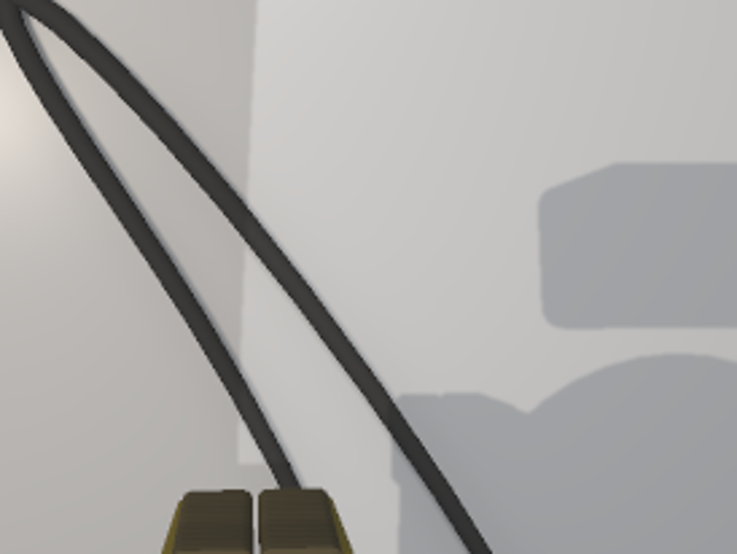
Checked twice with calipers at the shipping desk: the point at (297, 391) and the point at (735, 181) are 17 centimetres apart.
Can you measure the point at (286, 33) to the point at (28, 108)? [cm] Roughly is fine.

Approx. 9 centimetres.

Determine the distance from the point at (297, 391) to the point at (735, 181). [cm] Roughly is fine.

17 centimetres.

